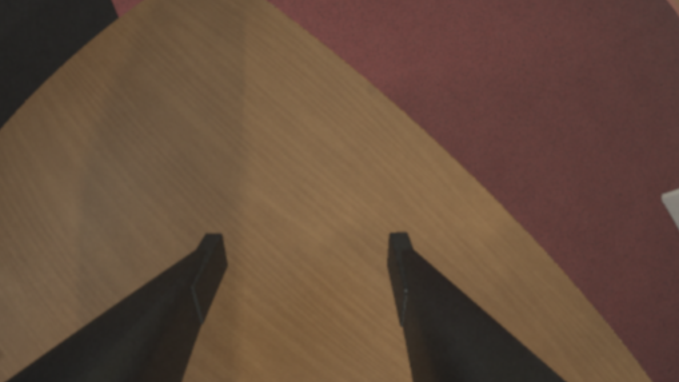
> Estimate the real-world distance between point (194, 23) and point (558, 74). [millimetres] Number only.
1691
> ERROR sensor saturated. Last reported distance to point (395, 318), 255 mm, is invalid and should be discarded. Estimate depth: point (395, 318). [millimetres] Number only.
150
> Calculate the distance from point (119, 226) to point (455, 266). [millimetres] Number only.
151
